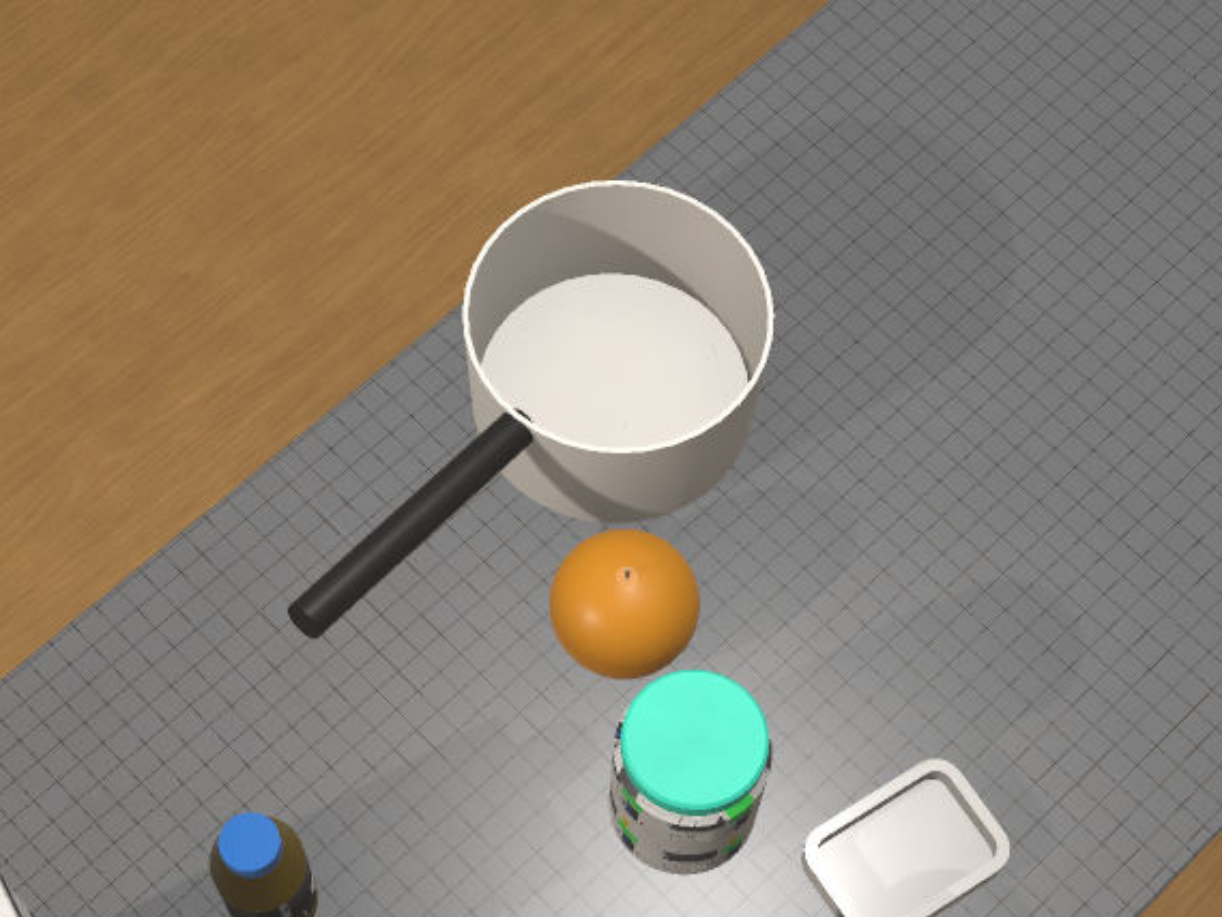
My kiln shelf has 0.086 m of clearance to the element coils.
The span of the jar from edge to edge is 0.076 m.
